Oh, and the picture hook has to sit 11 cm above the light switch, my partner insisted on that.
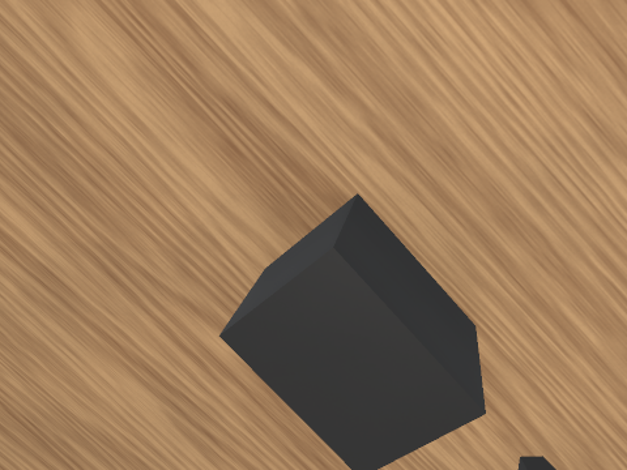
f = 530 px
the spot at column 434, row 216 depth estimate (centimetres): 16
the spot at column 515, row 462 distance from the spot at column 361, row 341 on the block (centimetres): 10
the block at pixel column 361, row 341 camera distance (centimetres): 13
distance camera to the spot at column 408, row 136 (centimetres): 15
